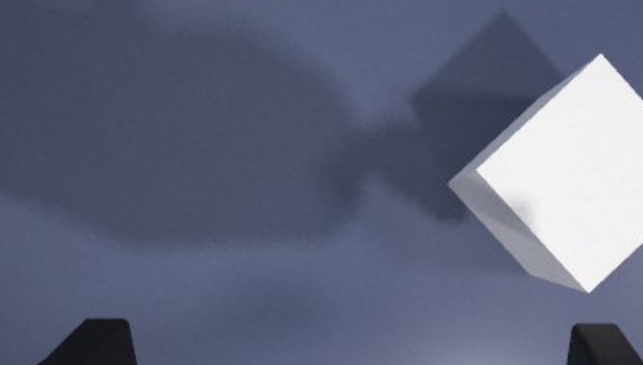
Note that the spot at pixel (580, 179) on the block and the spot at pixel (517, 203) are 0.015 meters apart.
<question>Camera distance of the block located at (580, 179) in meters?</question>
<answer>about 0.118 meters</answer>
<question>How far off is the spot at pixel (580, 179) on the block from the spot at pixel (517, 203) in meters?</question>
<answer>0.015 meters</answer>
